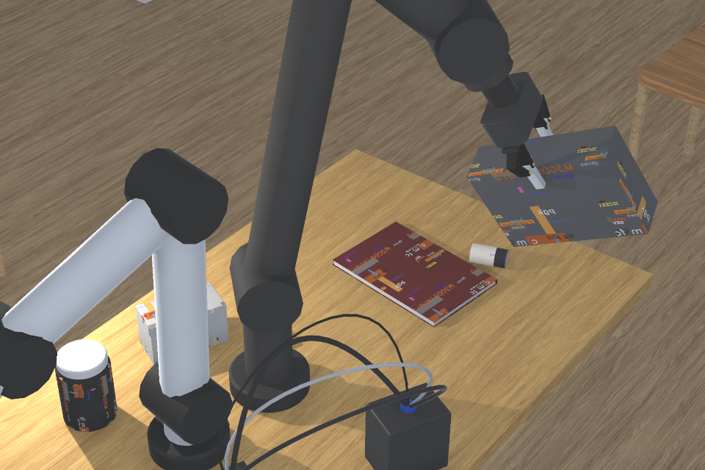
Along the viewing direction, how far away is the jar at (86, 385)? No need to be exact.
~1.8 meters
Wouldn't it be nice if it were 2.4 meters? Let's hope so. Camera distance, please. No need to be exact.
~1.8 meters
